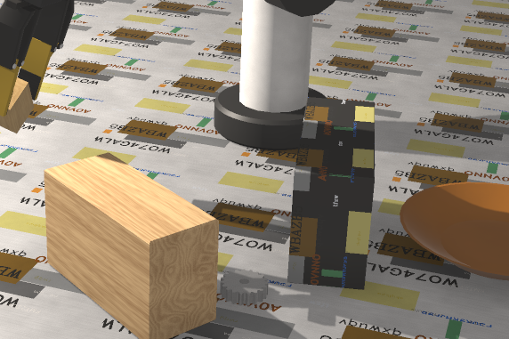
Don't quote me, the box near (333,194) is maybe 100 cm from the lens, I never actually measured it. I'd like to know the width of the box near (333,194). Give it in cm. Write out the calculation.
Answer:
Distance from the camera ≈ 81.5 cm
Edges: (292, 190), (372, 196)
Apparent size = sqrt((372 - 292)^2 + (196 - 190)^2) = 80 px
Focal length ≈ 1020 px
Actual size = distance from the camera * apparent size / focal length = 81.5 * 80 / 1020 = 6.4 cm
